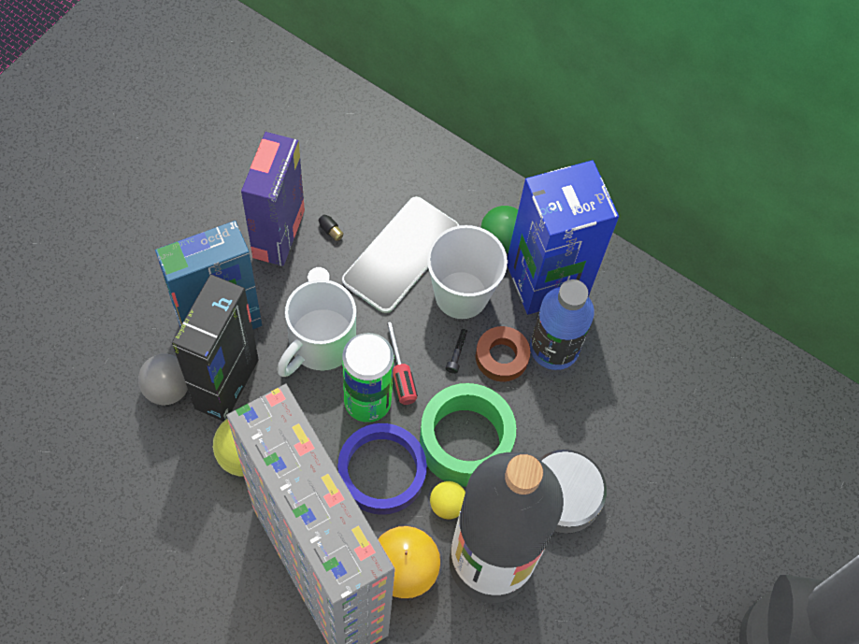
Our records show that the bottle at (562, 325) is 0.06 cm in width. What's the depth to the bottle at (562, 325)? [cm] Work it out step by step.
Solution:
0.06 cm can't be right, so I'll go by the picture.
True size ≈ 5.6 cm
Endpoints: (537, 316), (587, 332)
Size in the image = √((587 − 537)² + (332 − 316)²) = 52 px
Focal length ≈ 1230 px
Distance from the camera = focal length × true size ÷ size in the image = 1230 × 5.6 ÷ 52 = 132.5 cm
